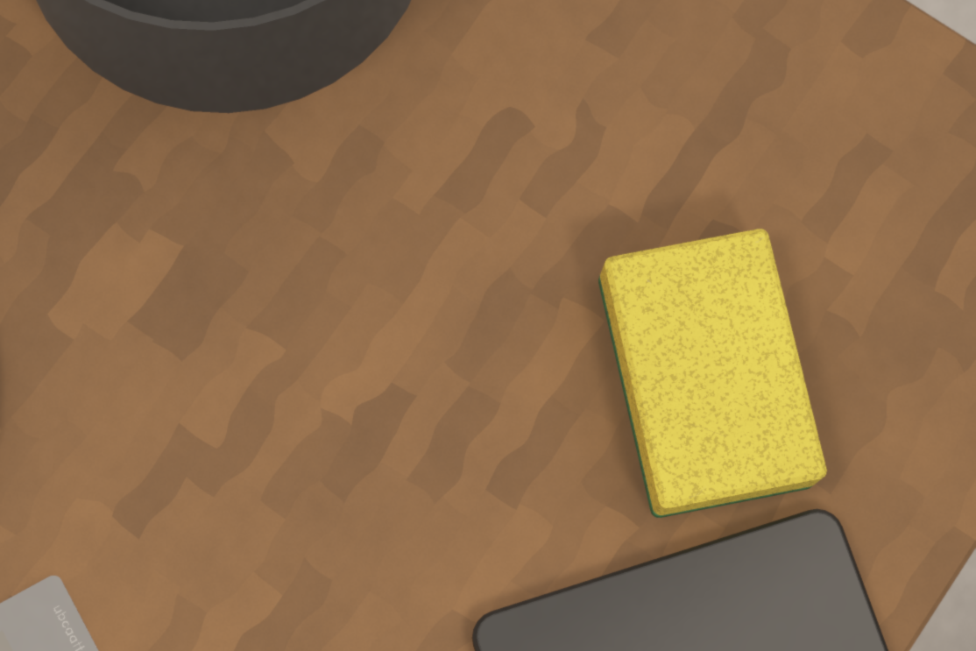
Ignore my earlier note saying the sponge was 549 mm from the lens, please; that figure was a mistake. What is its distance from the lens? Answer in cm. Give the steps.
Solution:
Physical size ≈ 6.5 cm
Endpoints: (624, 392), (796, 353)
Apparent size = sqrt((796 - 624)^2 + (392 - 353)^2) = 176 px
Focal length ≈ 2190 px
Distance from the camera = focal length * physical size / apparent size = 2190 * 6.5 / 176 = 80.9 cm
